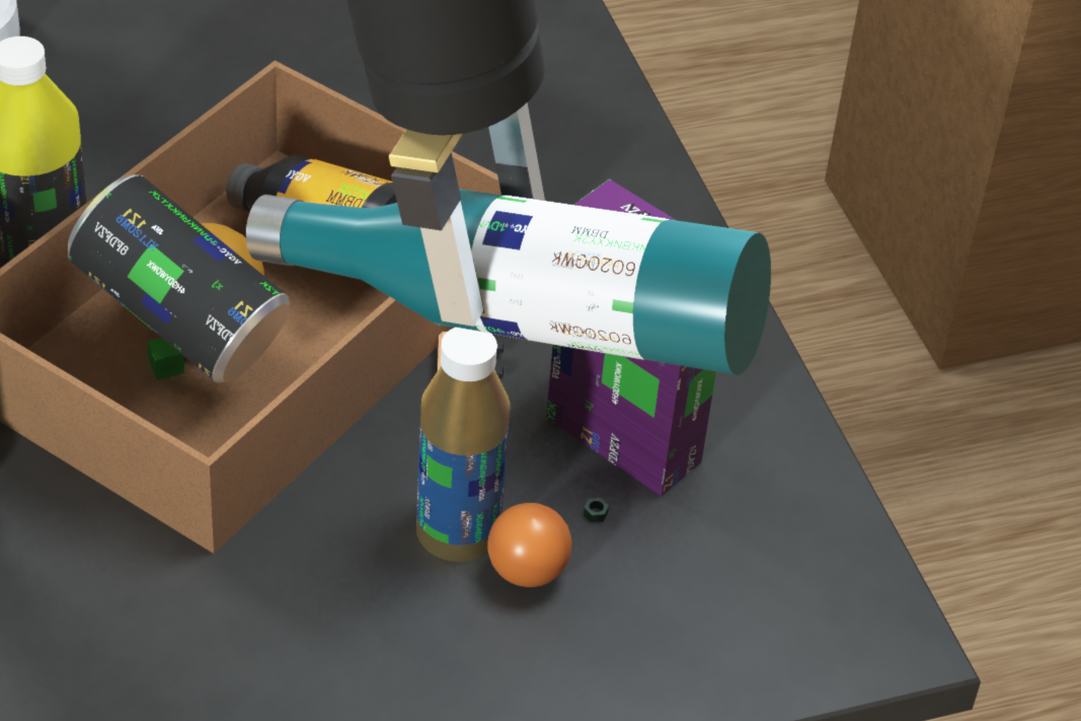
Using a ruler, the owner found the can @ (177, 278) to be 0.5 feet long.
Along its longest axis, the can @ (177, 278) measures 0.5 feet.
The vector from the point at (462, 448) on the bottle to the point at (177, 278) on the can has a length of 0.8 feet.
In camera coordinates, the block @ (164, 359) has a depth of 5.6 feet.
